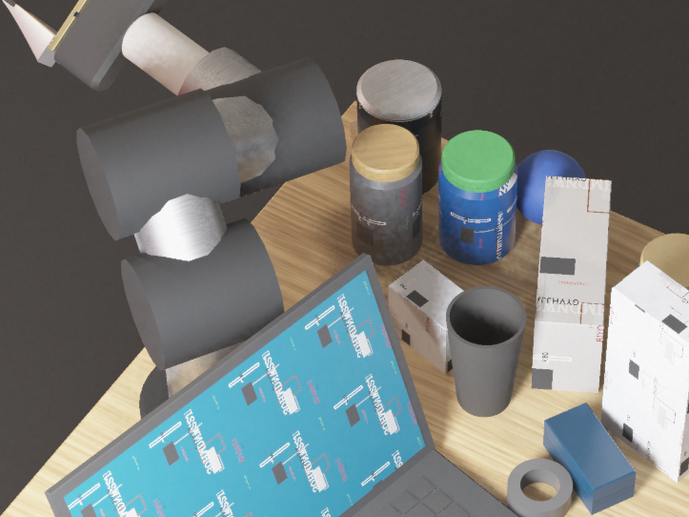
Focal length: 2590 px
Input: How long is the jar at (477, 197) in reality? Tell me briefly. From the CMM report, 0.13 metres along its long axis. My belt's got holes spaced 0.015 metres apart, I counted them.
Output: Along its longest axis, the jar at (477, 197) measures 0.13 metres.
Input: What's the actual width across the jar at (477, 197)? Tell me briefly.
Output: The physical width of the jar at (477, 197) comes out to 0.07 metres.
